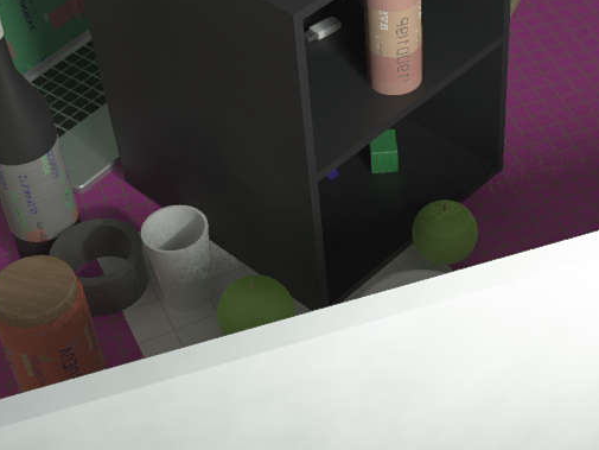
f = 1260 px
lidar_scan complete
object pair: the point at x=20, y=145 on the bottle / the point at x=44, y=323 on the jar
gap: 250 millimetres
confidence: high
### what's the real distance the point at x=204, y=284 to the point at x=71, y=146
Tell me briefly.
I get 364 millimetres.

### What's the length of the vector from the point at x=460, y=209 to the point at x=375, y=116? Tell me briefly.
It comes to 184 millimetres.

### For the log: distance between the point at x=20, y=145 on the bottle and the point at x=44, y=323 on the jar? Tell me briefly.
I get 250 millimetres.

